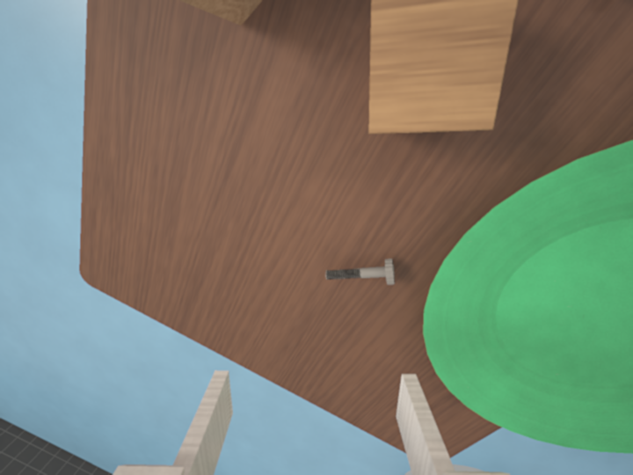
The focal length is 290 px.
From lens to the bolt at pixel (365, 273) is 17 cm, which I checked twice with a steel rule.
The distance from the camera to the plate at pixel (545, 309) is 16 cm.
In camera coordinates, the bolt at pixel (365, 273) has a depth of 17 cm.
